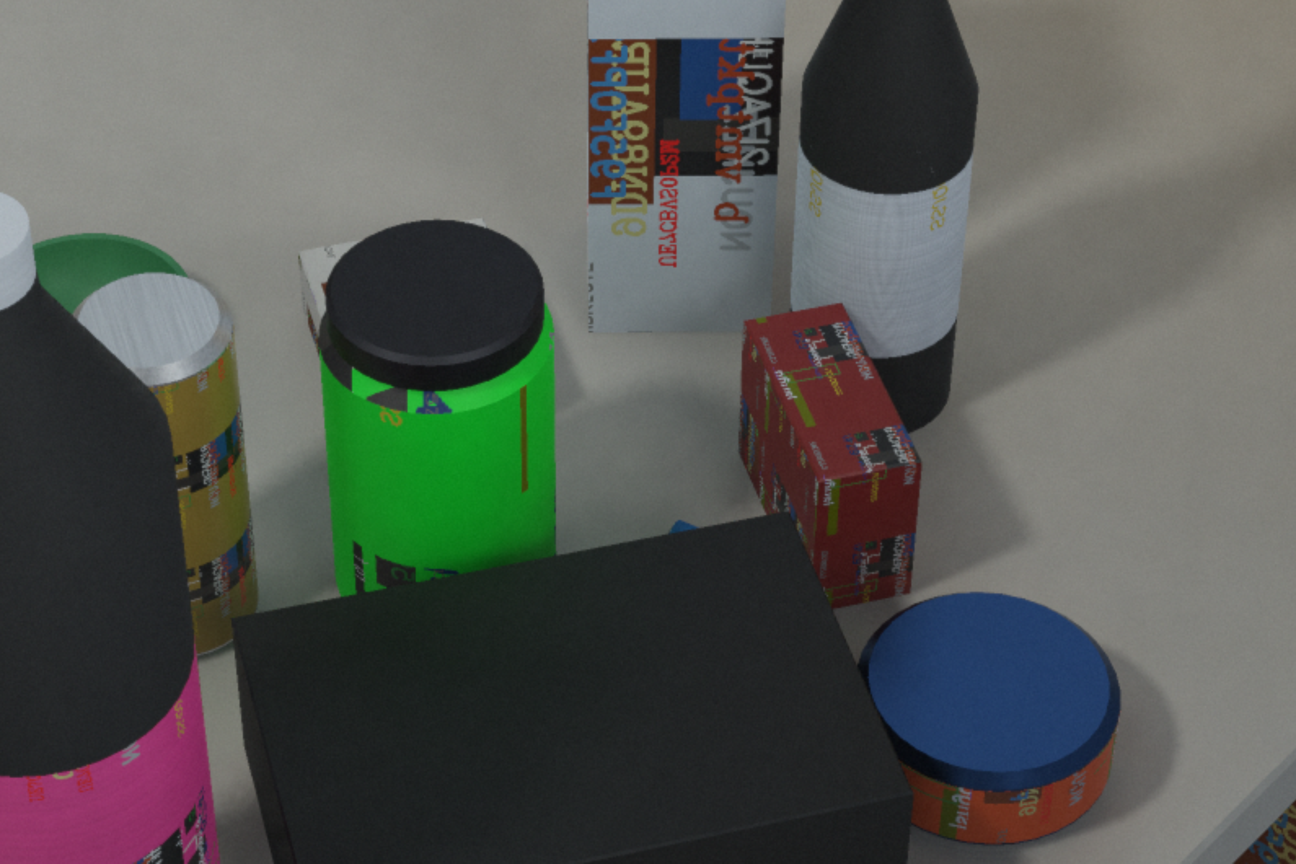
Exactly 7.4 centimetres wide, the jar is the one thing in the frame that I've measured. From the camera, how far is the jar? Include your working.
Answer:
Physical span = 7.4 cm (your figure)
Opposite edges: (325, 412), (553, 396)
Span in the image = √((553 − 325)² + (412 − 396)²) = 229 px
Focal length ≈ 3380 px
Depth = focal length × physical span / span in the image = 3380 × 7.4 / 229 = 109.2 cm
